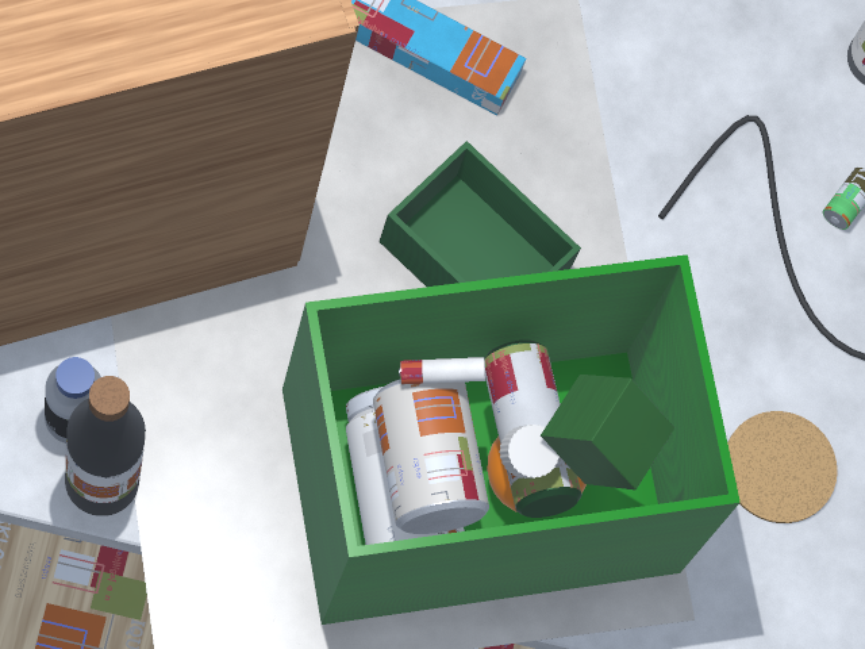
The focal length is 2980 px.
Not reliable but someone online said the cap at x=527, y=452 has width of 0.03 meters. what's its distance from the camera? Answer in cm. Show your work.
Physical size ~ 3.6 cm
Edges: (504, 464), (546, 442)
Size in the image = sqrt((546 - 504)**2 + (464 - 442)**2) = 47 px
Distance = focal length * physical size / size in the image = 2980 * 3.6 / 47 = 228.3 cm
